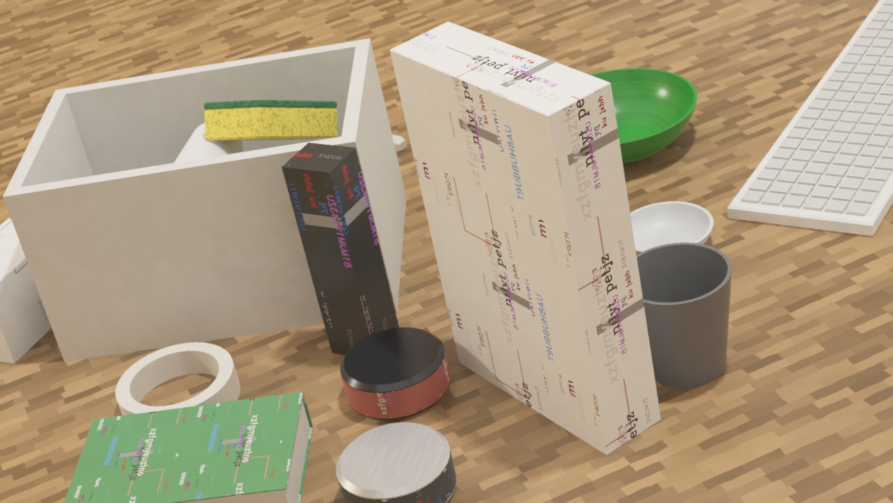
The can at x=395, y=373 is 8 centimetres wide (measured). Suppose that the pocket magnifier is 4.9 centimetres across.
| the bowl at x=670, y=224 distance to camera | 142 centimetres. |
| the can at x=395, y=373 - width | 8 centimetres. |
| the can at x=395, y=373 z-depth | 126 centimetres. |
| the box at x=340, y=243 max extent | 16 centimetres. |
